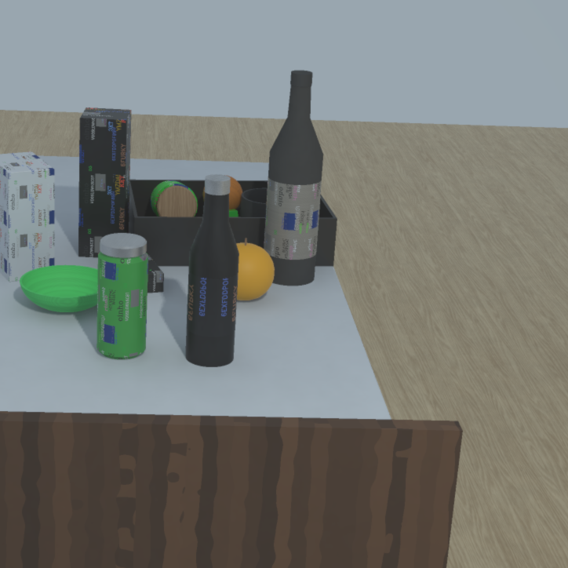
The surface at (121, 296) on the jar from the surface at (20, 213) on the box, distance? They're about 0.31 m apart.
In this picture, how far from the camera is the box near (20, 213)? Maybe 1.82 m.
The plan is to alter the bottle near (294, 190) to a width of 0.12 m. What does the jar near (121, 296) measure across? Maybe 0.06 m.
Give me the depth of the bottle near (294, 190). Roughly 1.83 m from the viewpoint.
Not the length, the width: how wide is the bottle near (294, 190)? Approximately 0.07 m.
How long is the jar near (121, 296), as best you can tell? 0.15 m end to end.
